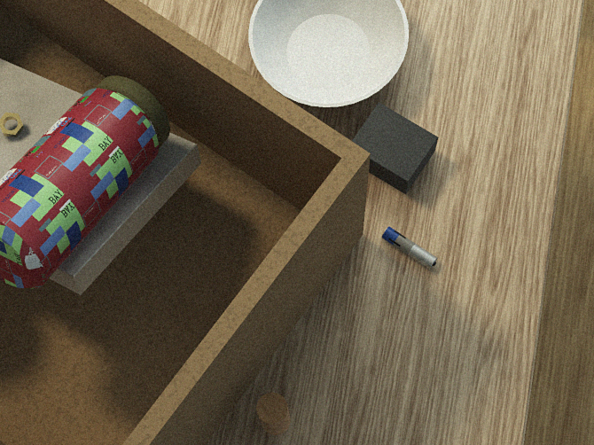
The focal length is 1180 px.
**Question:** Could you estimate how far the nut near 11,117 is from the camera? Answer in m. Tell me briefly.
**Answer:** About 0.871 m.

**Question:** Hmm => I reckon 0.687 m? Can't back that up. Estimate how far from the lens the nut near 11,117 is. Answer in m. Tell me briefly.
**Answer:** Roughly 0.871 m from the viewpoint.

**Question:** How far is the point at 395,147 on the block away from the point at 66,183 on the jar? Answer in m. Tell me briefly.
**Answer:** Approximately 0.267 m.

